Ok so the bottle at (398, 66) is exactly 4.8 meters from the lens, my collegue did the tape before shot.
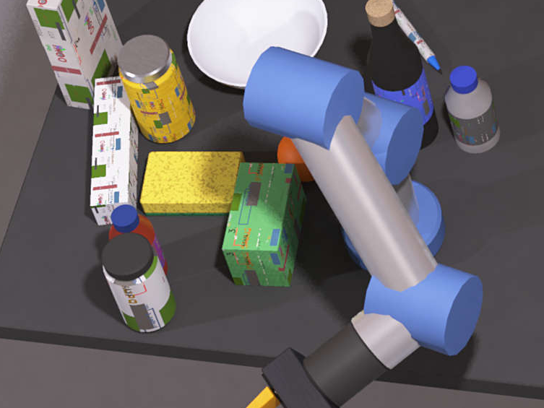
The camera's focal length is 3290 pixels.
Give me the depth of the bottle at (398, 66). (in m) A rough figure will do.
The stated value is 4.8 meters.
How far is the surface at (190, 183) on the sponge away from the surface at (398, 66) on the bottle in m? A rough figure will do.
It comes to 0.4 meters.
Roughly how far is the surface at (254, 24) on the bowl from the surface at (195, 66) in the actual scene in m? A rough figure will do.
0.1 meters
